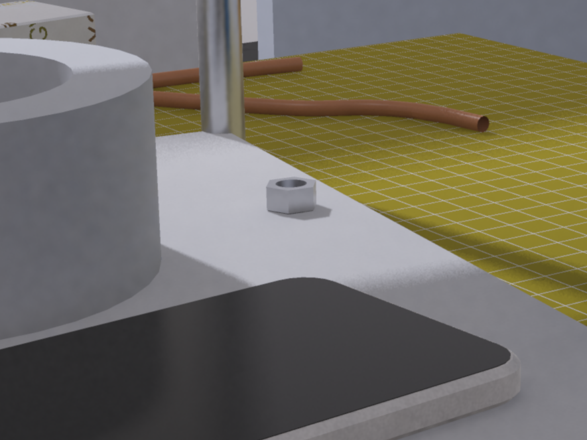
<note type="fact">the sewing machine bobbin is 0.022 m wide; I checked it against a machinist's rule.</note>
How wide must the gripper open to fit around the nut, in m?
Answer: 0.013 m
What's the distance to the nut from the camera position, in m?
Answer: 0.488 m
